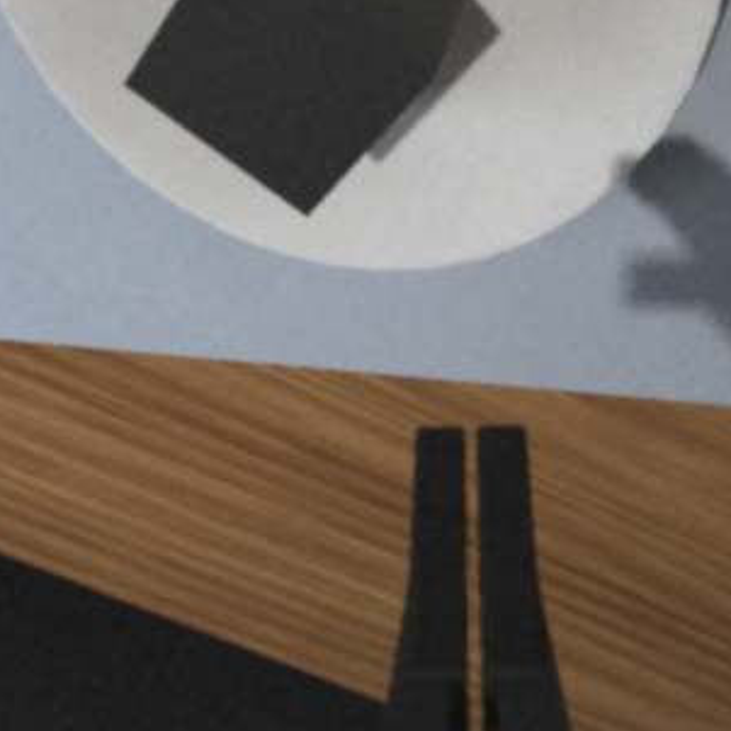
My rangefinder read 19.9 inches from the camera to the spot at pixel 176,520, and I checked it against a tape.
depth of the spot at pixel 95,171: 13.8 inches
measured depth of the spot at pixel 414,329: 14.6 inches
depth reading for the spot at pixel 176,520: 19.9 inches
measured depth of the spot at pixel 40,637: 94.8 inches
